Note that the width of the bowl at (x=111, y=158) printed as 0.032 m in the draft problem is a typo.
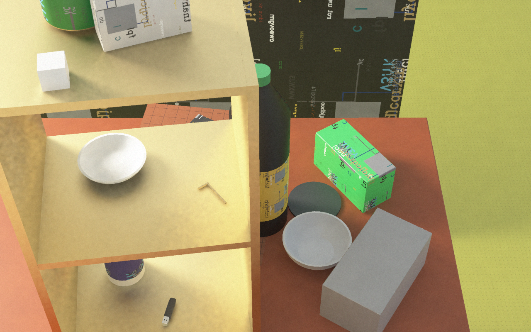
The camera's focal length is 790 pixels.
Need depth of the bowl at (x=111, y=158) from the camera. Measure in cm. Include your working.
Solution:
Physical span ≈ 8.6 cm
Endpoints: (77, 158), (145, 158)
Span in the image = 145 - 77 = 68 px
Depth = focal length × physical span / span in the image = 790 × 8.6 / 68 = 99.9 cm
